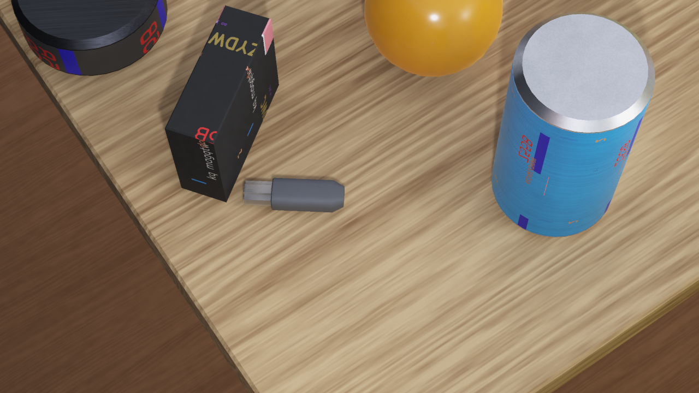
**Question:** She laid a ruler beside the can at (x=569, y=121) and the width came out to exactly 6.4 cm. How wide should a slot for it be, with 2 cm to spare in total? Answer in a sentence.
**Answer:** That comes to 8.4 cm.

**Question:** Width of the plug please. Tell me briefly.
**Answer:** 1.7 cm wide.

